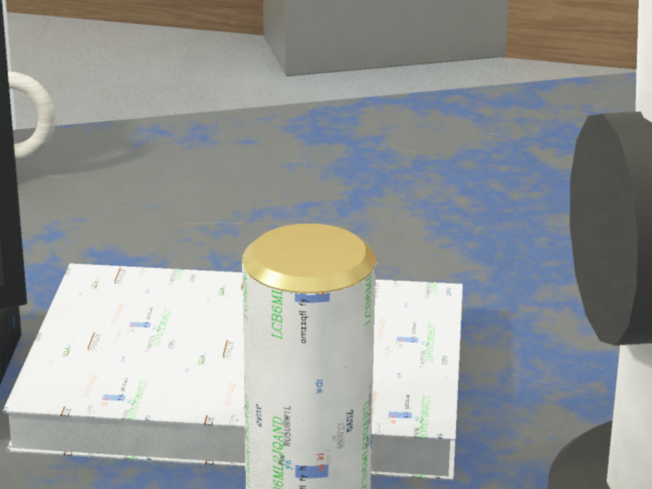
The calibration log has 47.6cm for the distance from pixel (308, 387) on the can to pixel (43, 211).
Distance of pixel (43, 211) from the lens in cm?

132.2

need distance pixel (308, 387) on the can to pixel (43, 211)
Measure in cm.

47.6

